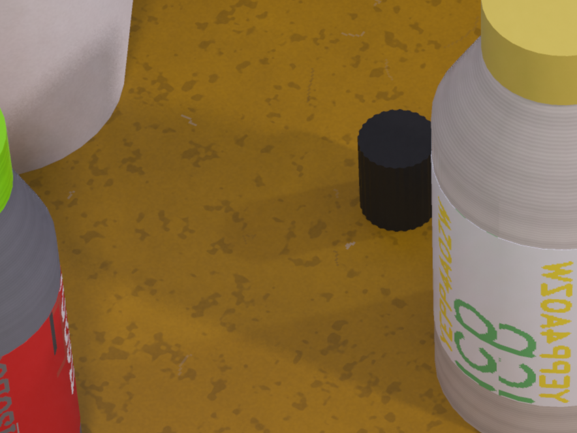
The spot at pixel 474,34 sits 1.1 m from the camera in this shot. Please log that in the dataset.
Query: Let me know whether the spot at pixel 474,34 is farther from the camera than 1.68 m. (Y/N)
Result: N
